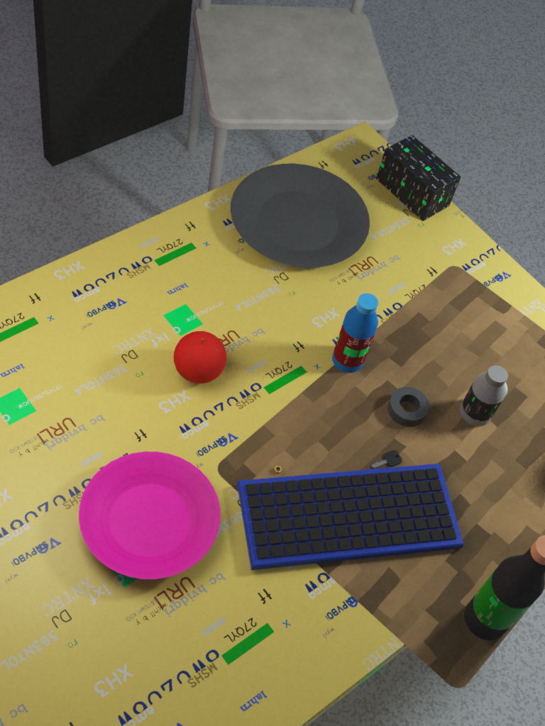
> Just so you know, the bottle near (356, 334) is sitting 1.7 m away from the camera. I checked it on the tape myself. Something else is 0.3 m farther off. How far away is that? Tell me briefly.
That comes to 2 m.
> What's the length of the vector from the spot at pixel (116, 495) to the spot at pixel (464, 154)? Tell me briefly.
Straight line: 2.23 m.
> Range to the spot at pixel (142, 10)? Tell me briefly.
The camera is 2.85 m from the spot at pixel (142, 10).
